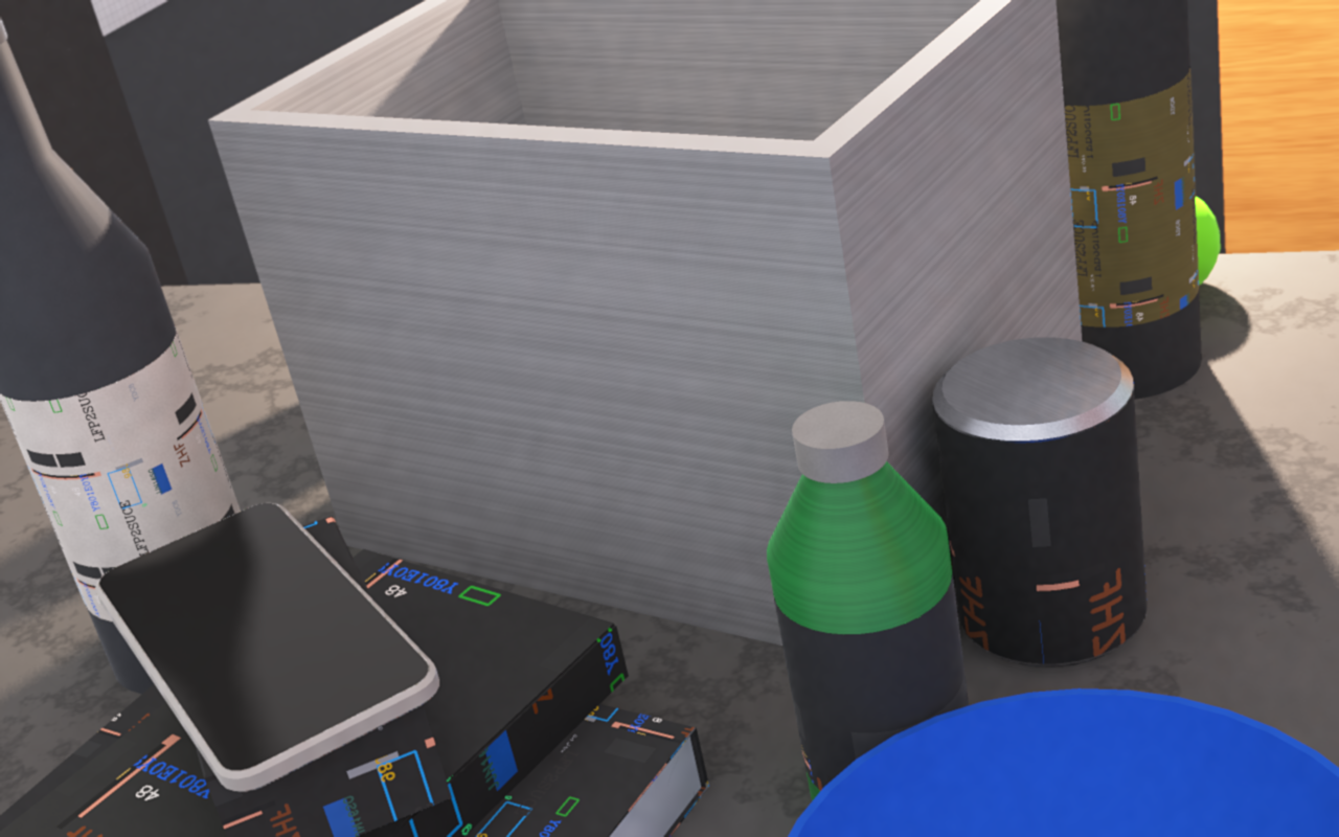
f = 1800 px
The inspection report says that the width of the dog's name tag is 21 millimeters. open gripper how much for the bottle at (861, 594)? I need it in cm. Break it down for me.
Depth ≈ 60.1 cm
Edges: (777, 610), (951, 577)
Span in the image = sqrt((951 - 777)^2 + (610 - 577)^2) = 177 px
Actual span = depth * span in the image / focal length = 60.1 * 177 / 1800 = 5.9 cm
